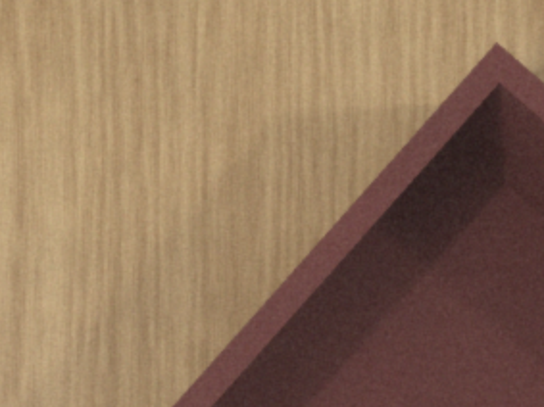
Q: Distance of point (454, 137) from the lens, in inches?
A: 12.6 inches
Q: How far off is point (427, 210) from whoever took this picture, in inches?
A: 12.6 inches
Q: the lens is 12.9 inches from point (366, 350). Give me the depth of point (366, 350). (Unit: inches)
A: 12.9 inches
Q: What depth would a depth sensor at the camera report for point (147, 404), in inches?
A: 12.9 inches
